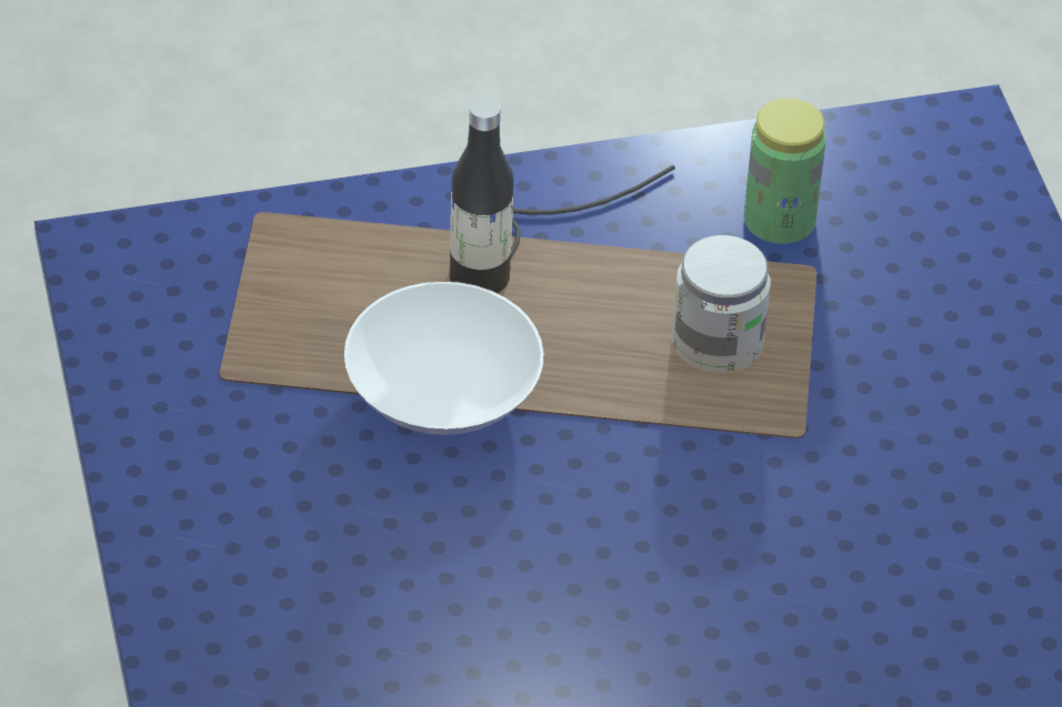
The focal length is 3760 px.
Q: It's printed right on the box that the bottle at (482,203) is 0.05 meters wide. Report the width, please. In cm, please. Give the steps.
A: True size = 5.0 cm (as stated)
No estimate is needed, so the answer is 5.0 cm.
